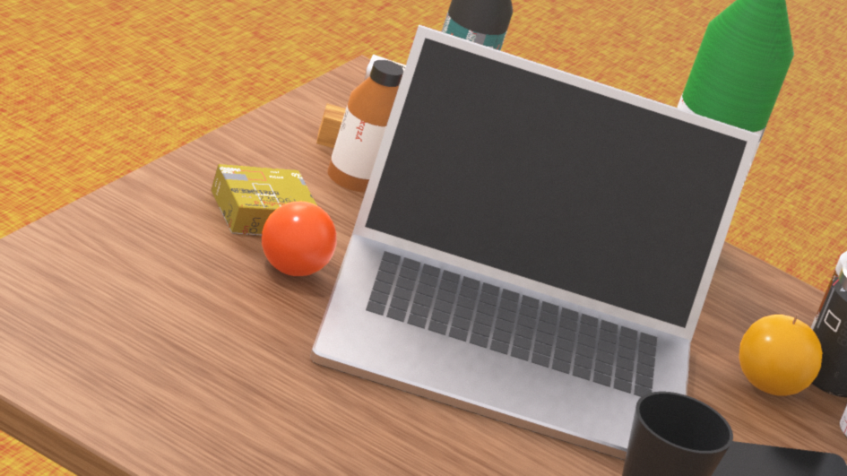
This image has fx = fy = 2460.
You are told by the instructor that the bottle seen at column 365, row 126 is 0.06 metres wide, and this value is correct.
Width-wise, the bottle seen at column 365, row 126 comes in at 0.06 metres.
